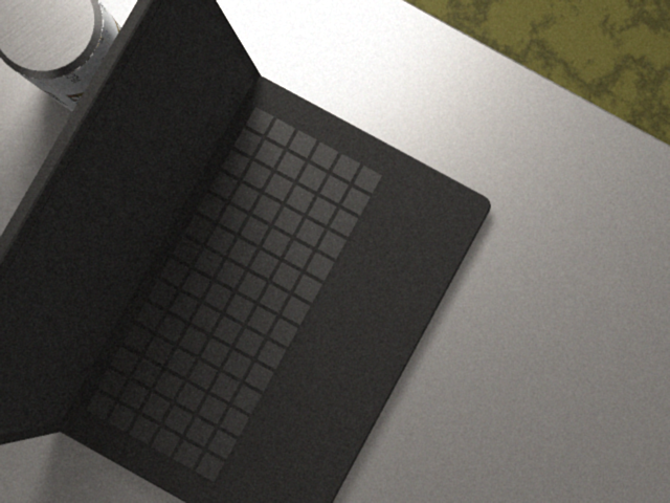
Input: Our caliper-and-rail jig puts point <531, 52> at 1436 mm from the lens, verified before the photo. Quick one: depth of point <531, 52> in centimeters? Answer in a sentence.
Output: Point <531, 52> has a depth from the camera of 143.6 cm.
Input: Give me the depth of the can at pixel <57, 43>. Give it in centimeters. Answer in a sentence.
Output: The camera is separated from the can at pixel <57, 43> by 48.3 cm.
